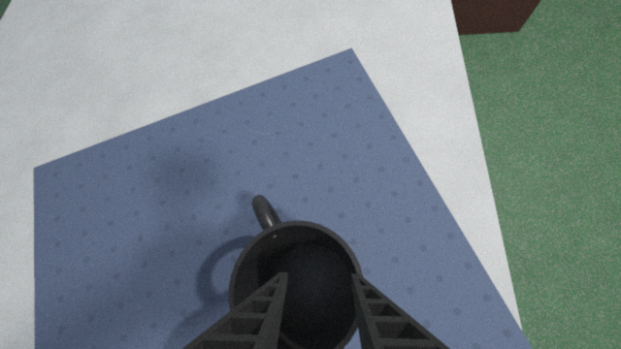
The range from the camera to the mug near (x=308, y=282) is 24.3 centimetres.
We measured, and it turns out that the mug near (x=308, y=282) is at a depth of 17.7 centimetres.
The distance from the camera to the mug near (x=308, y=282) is 17.7 centimetres.
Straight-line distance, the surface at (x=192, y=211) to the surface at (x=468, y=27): 99.6 centimetres.
